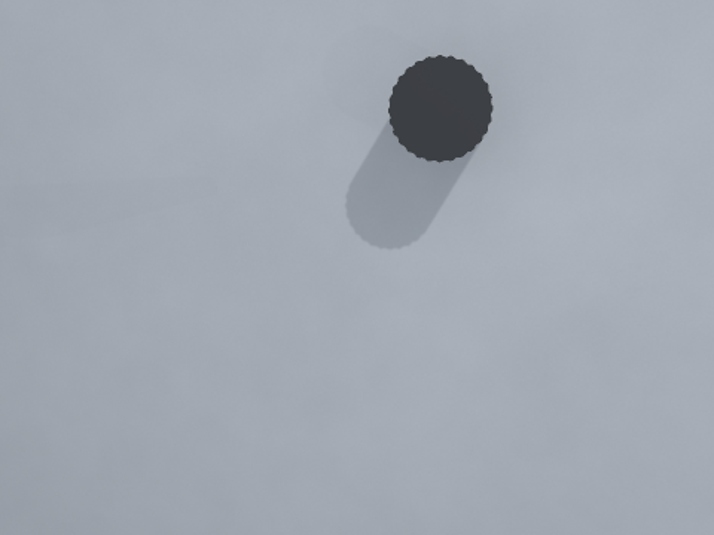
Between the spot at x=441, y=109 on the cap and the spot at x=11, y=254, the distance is 18 cm.
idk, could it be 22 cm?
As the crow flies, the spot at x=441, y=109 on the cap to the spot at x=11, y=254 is 18 cm.
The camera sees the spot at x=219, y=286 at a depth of 25 cm.
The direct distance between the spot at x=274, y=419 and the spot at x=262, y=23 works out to 14 cm.
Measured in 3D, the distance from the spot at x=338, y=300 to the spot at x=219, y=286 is 5 cm.
